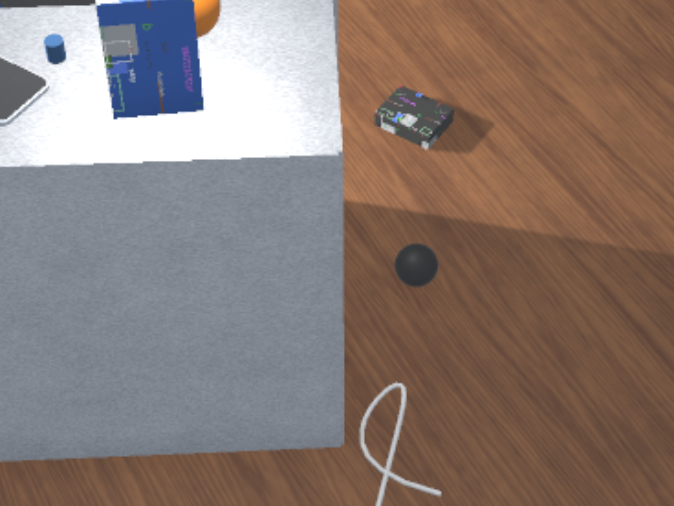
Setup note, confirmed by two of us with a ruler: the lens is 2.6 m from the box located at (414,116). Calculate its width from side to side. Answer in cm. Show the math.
Distance = 260.0 cm (your figure)
Edges: (385, 103), (444, 131)
Size in pixels = sqrt((444 - 385)^2 + (131 - 103)^2) = 65 px
Focal length: about 1520 px
Physical size = distance * size in pixels / focal length = 260.0 * 65 / 1520 = 11.1 cm
